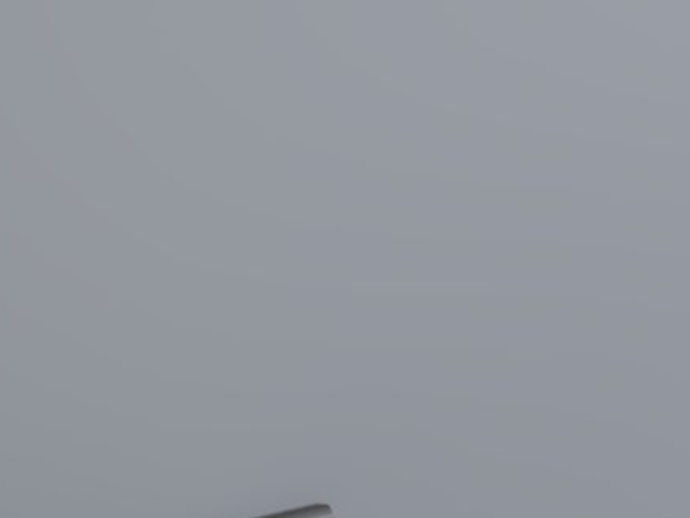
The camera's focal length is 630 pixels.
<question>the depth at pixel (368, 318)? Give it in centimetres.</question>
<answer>The distance from the camera to pixel (368, 318) is 11.7 cm.</answer>
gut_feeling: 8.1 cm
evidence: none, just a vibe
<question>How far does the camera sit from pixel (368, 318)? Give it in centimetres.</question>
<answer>Pixel (368, 318) has a depth from the camera of 11.7 cm.</answer>
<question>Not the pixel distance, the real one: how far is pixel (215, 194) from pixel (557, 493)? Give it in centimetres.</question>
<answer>Between pixel (215, 194) and pixel (557, 493), the distance is 12.1 cm.</answer>
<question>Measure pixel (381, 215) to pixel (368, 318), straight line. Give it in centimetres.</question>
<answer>From pixel (381, 215) to pixel (368, 318) it is 2 cm.</answer>
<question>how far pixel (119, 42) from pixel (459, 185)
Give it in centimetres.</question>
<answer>Straight-line distance, pixel (119, 42) to pixel (459, 185): 6.1 cm.</answer>
